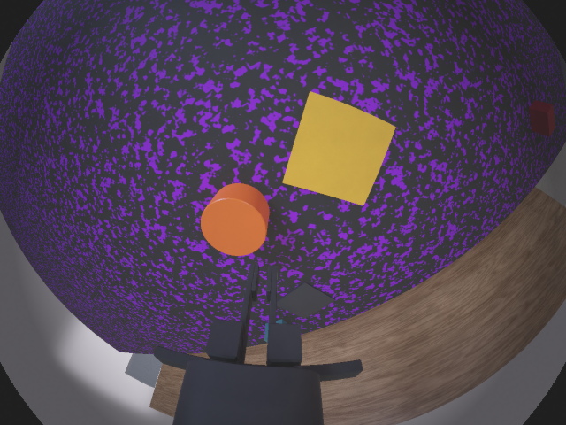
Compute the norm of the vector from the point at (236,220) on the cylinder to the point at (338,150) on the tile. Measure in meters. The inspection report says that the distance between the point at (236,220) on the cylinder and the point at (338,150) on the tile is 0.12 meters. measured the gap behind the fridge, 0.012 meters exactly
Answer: 0.12
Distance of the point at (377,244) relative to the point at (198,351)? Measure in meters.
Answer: 0.54
